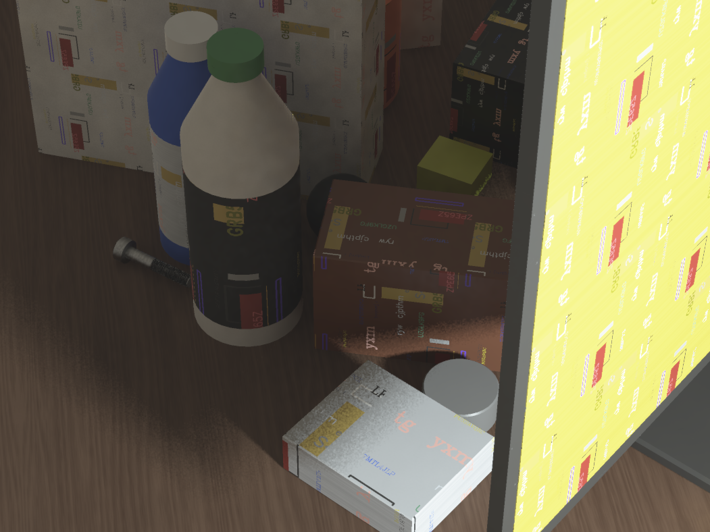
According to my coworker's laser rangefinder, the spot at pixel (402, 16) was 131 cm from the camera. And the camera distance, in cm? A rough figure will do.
131 cm
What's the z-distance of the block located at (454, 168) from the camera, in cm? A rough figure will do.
122 cm
